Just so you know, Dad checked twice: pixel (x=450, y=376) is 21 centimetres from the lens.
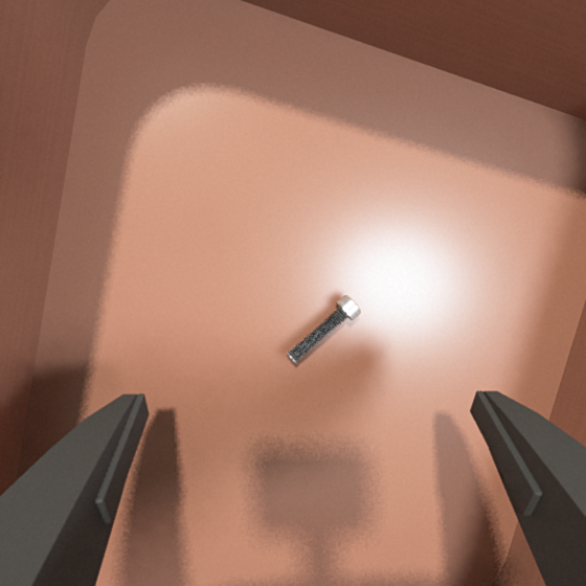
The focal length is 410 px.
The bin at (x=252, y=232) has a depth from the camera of 18.1 centimetres.
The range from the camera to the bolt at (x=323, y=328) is 18.6 centimetres.
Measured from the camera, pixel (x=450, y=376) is 21 centimetres away.
